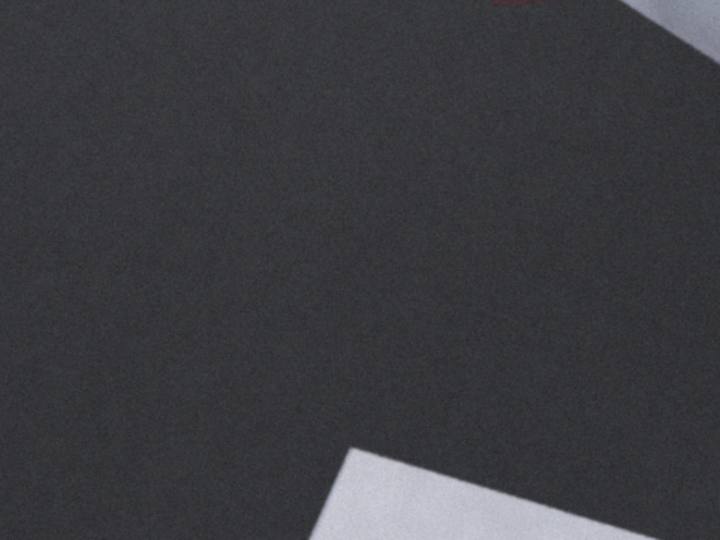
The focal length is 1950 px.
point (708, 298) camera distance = 191.5 cm
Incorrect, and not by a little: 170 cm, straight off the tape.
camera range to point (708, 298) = 170 cm
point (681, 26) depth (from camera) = 47.9 cm
